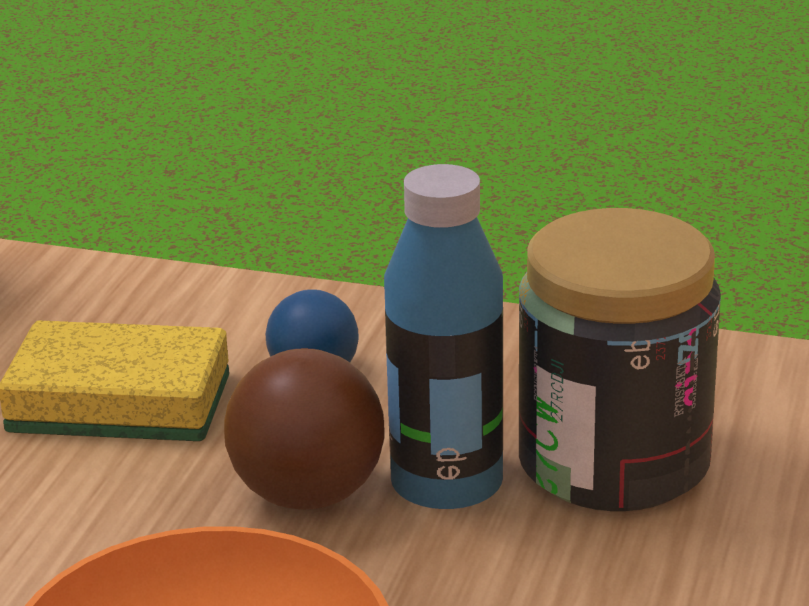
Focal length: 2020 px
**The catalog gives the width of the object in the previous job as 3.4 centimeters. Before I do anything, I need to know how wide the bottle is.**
4.7 centimeters

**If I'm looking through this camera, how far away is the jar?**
About 79.8 centimeters from the camera.

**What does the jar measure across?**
About 8 centimeters.

